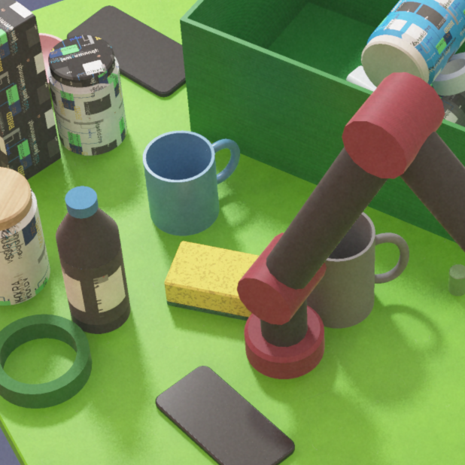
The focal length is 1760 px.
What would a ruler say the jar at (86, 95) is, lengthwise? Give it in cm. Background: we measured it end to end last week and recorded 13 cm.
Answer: 13 cm
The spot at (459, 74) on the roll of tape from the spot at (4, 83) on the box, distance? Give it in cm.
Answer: about 47 cm
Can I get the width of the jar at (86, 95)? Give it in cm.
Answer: about 7 cm
